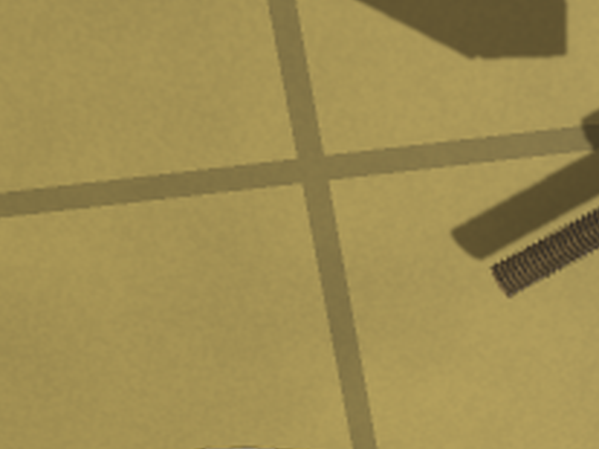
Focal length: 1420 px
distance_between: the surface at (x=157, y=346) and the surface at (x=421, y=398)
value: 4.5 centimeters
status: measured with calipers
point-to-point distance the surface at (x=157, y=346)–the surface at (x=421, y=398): 4.5 centimeters
